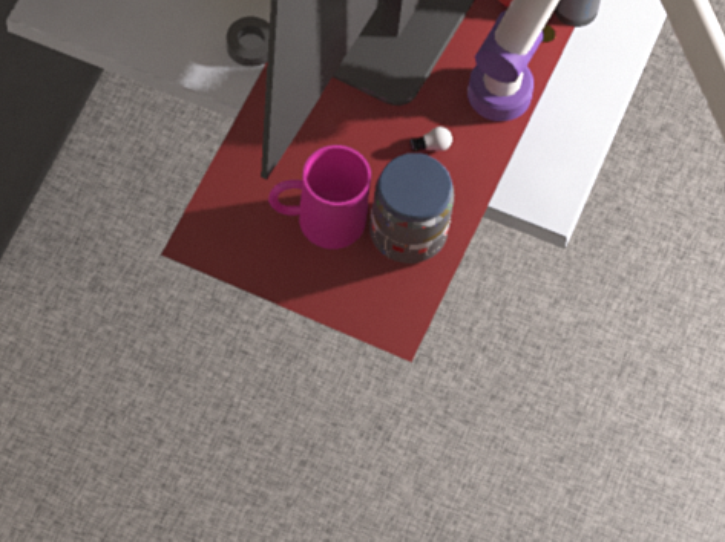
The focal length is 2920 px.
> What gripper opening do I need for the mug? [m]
0.11
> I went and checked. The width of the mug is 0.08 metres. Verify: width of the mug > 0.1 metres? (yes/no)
no
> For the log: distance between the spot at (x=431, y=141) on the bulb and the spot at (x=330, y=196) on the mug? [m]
0.1
